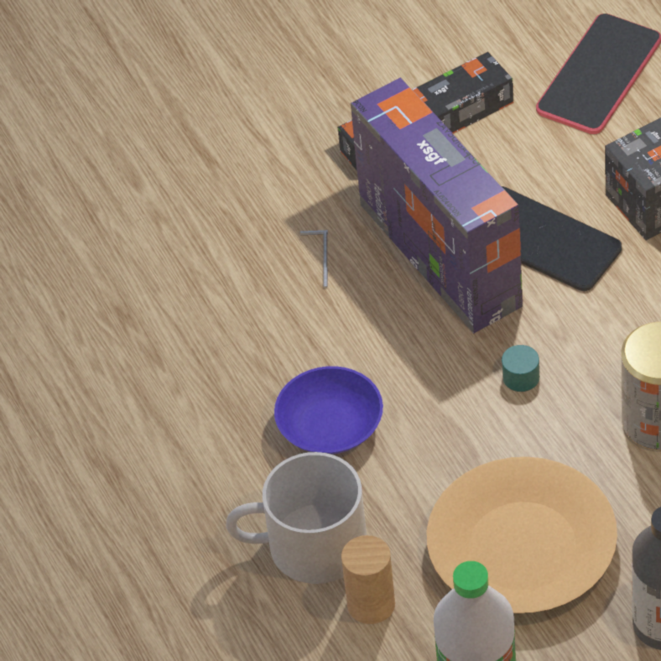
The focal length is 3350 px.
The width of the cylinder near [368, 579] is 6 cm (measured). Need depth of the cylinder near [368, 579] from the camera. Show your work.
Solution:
Physical size ≈ 6.0 cm (as stated)
Edges: (344, 582), (392, 577)
Size in the image = √((392 − 344)² + (582 − 577)²) = 48 px
Distance = focal length × physical size ÷ size in the image = 3350 × 6.0 ÷ 48 = 418.8 cm
